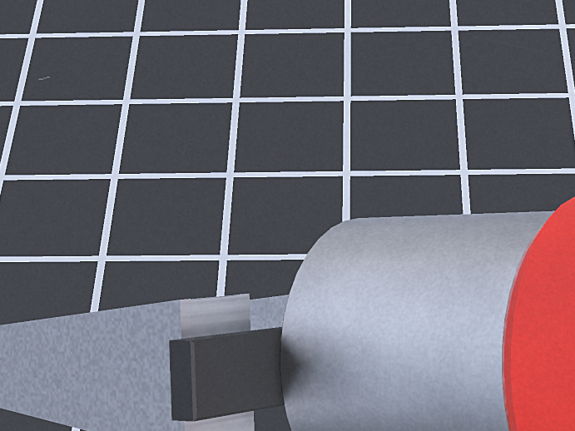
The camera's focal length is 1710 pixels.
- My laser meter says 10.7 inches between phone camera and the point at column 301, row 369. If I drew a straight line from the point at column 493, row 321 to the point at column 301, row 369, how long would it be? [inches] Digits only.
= 1.4
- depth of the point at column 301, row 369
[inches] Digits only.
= 10.7
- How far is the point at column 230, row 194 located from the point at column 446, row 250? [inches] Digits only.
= 14.9
